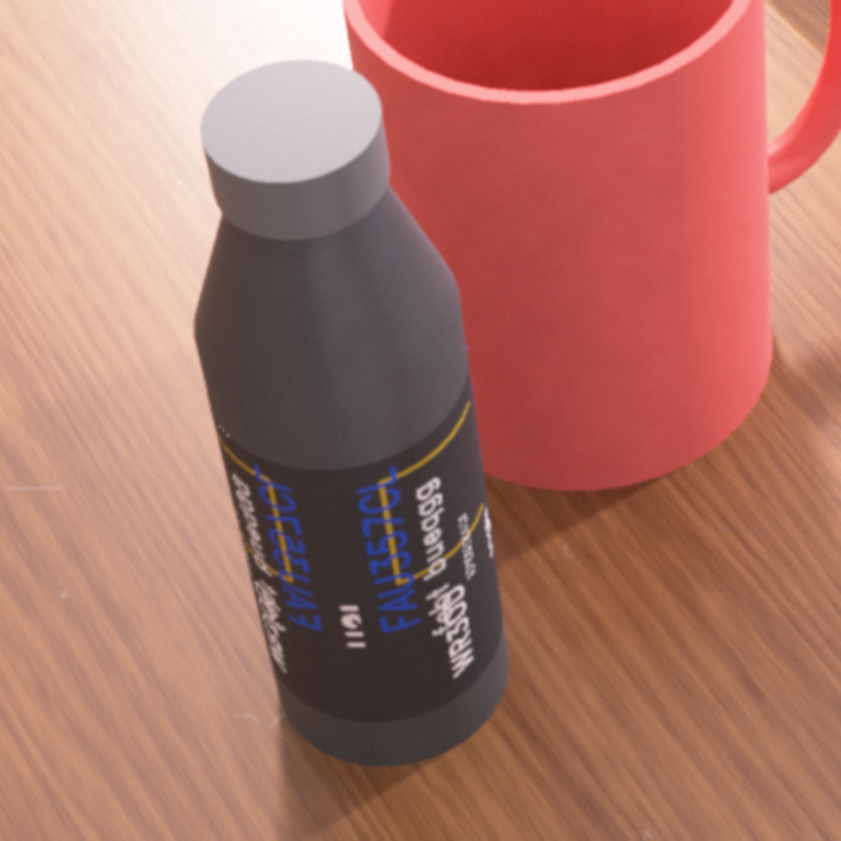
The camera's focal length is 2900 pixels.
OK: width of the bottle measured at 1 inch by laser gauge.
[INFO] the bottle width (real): 1 inch
